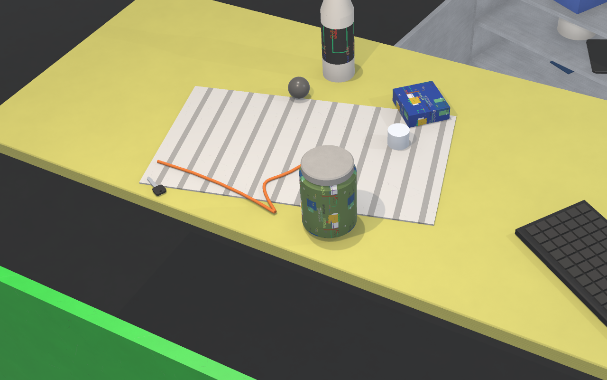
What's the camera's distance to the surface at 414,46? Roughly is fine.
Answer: 224 cm
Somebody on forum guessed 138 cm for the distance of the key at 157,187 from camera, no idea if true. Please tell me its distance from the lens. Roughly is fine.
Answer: 143 cm
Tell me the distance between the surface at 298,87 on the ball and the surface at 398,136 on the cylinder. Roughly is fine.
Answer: 22 cm
